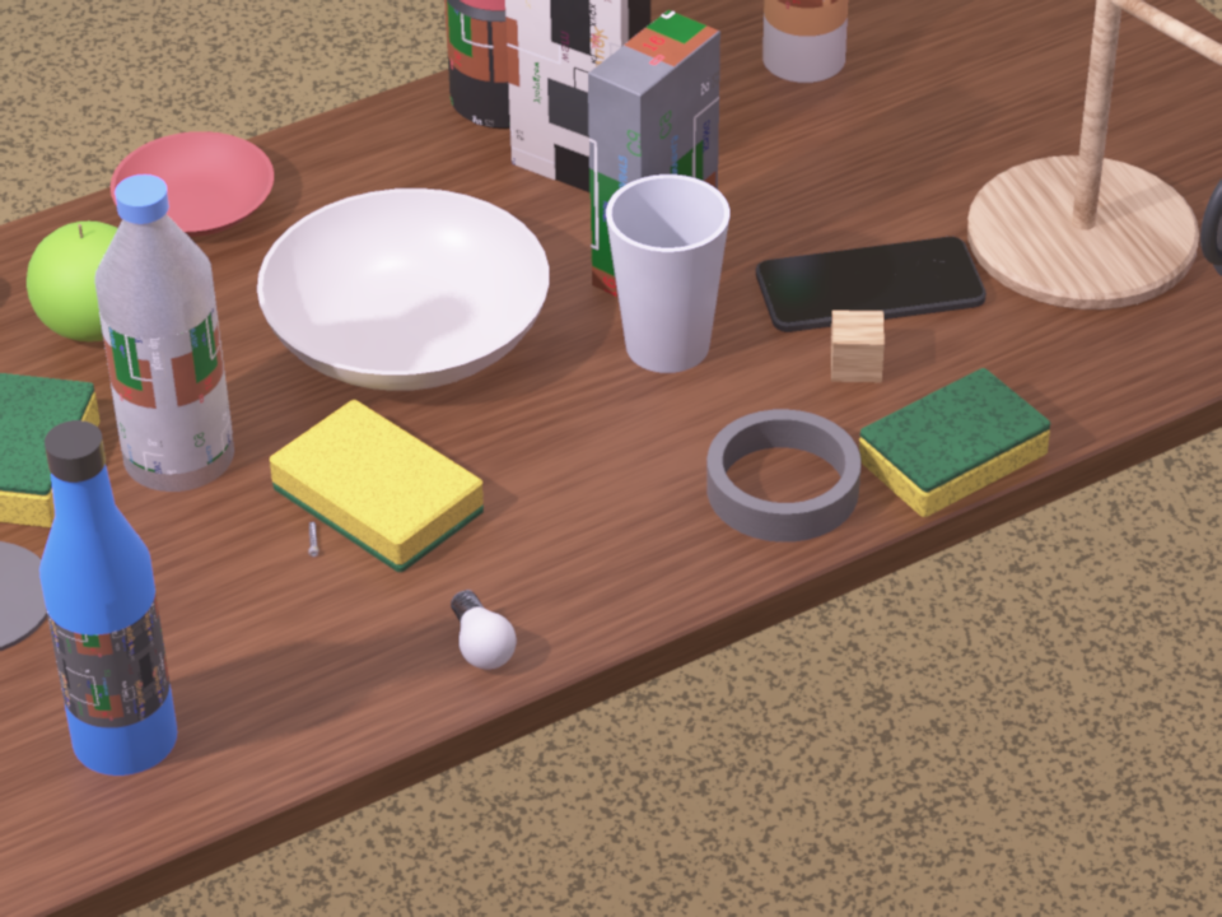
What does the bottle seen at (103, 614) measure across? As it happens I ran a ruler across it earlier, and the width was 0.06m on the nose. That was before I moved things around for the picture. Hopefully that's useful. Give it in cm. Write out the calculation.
Physical span = 6.0 cm, as given
There's nothing to calculate: the width is 6.0 cm.
